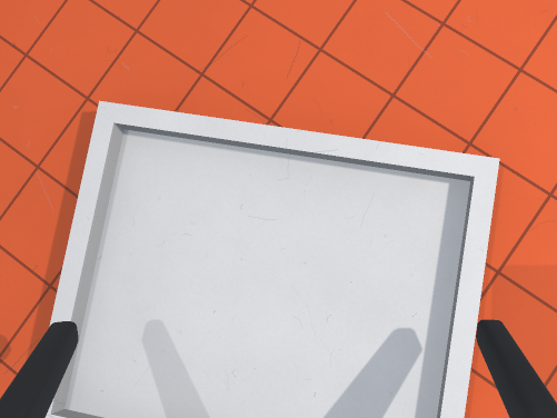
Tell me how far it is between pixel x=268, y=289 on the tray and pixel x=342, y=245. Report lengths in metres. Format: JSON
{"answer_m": 0.027}

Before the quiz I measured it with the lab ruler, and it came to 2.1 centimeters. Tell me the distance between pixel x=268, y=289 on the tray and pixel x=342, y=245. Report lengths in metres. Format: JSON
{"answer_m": 0.021}

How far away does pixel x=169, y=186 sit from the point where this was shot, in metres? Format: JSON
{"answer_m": 0.167}

